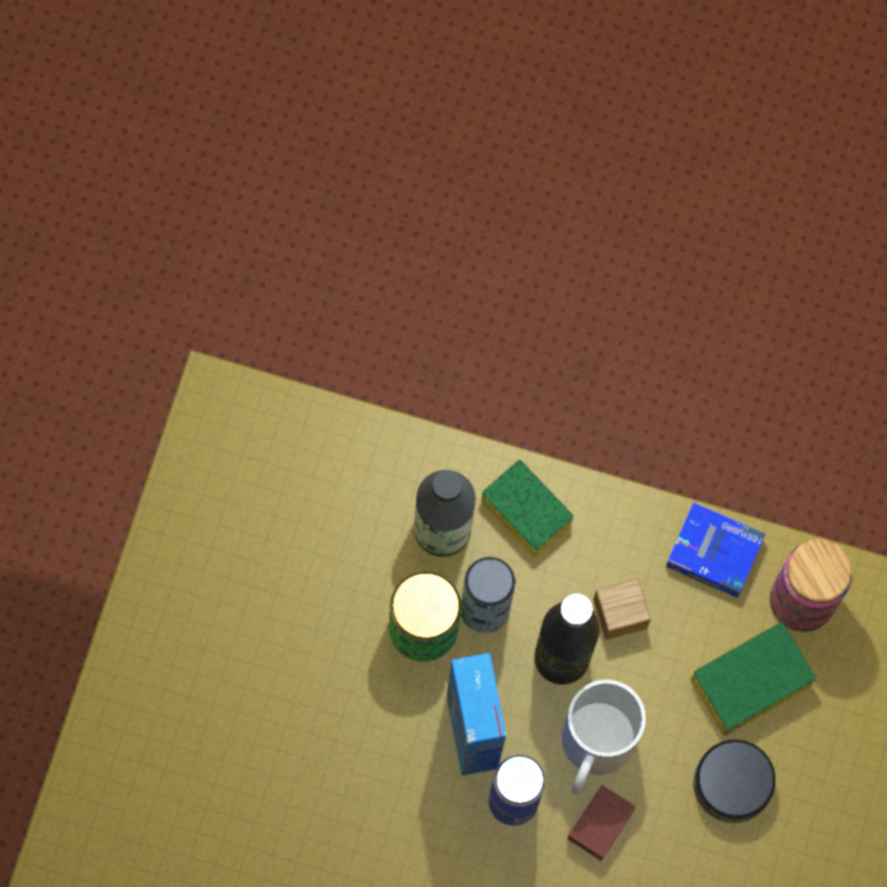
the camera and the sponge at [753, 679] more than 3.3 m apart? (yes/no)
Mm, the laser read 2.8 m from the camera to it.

No

